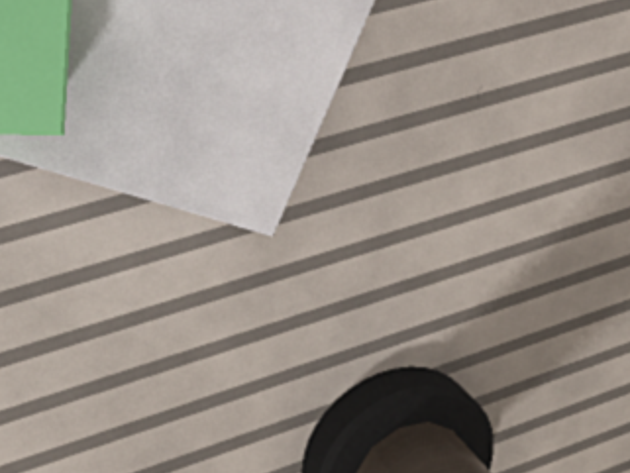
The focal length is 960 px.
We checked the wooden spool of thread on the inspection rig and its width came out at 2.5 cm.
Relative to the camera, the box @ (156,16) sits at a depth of 30 cm.
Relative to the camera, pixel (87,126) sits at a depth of 30 cm.
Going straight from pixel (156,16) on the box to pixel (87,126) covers 4 cm.
